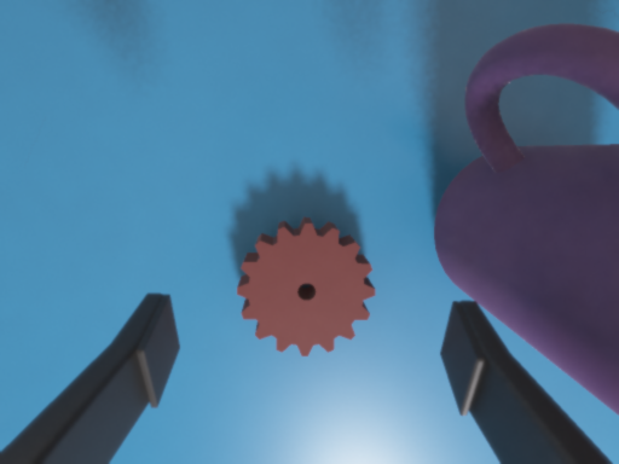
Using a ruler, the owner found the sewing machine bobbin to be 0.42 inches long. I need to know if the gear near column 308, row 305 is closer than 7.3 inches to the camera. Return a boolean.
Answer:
True
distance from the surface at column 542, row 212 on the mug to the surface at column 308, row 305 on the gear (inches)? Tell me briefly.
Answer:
The distance is about 3.3 inches.
